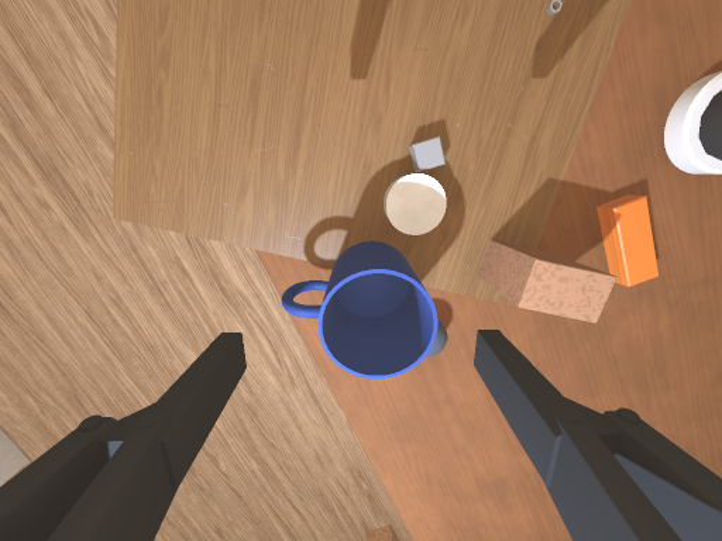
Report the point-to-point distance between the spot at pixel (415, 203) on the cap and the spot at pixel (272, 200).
Somewhere around 0.14 m.
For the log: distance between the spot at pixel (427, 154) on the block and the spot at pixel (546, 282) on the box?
My estimate is 0.145 m.
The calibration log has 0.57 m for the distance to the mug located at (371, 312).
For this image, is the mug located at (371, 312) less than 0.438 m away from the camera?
no
